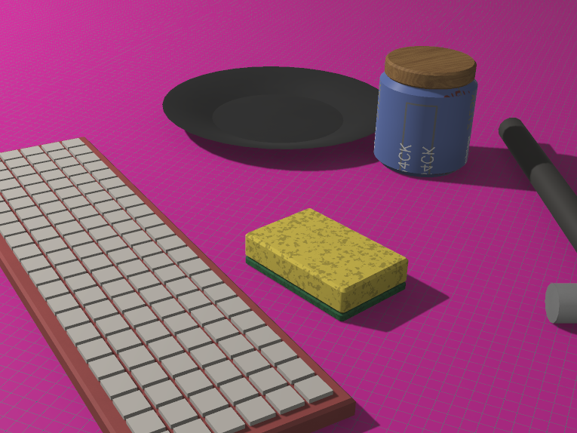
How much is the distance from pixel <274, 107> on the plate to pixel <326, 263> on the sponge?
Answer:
Approximately 35.5cm
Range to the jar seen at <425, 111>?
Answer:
Approximately 75.3cm
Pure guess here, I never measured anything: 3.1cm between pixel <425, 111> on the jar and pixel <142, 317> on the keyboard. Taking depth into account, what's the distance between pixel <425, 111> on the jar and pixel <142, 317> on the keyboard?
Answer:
Approximately 32.9cm
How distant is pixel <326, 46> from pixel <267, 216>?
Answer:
Approximately 47.5cm
